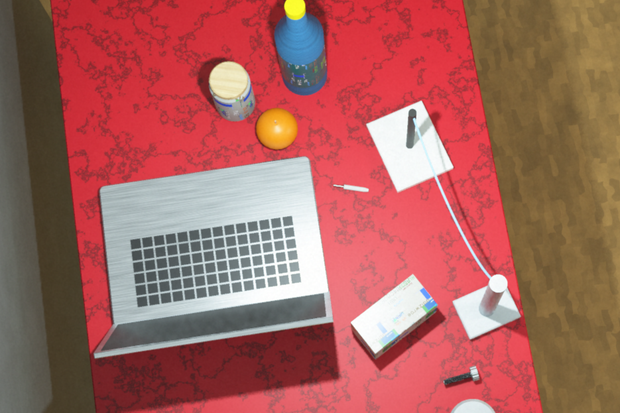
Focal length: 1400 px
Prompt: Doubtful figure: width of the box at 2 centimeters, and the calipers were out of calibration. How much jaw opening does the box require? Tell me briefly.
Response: Approximately 7 centimeters.

